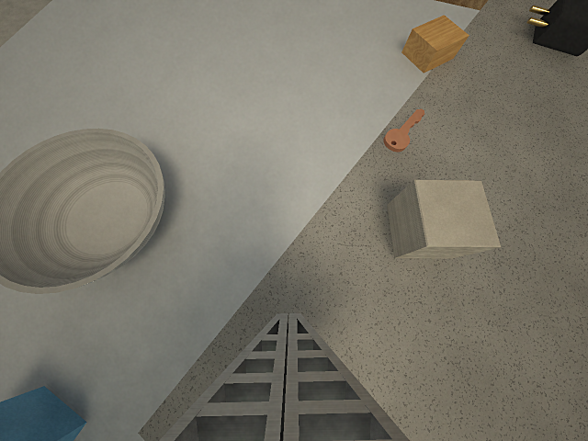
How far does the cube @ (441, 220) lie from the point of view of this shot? 0.114 m
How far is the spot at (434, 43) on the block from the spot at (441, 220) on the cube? 0.164 m
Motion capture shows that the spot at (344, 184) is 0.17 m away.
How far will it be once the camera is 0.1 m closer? 0.07 m
